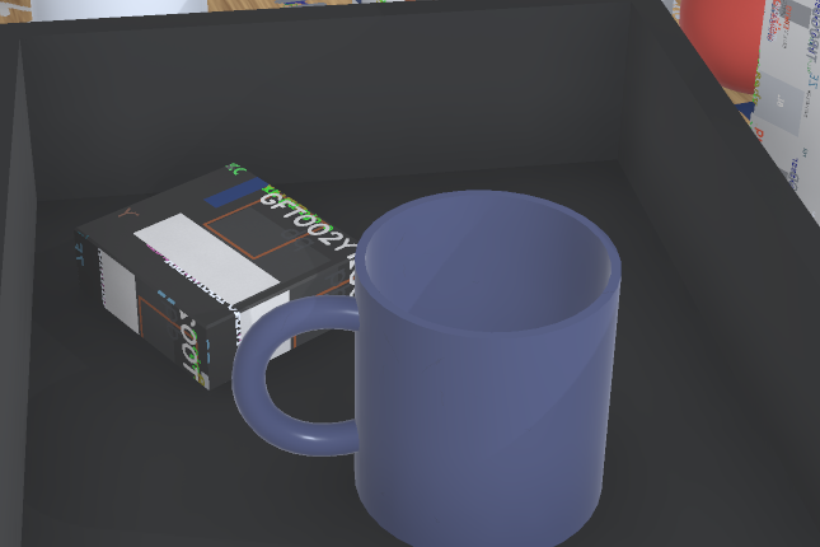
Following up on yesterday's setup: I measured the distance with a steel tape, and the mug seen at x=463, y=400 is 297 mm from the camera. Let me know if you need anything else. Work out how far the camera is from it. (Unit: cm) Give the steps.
Distance ≈ 29.7 cm (as stated)
No estimate is needed, so the answer is 29.7 cm.
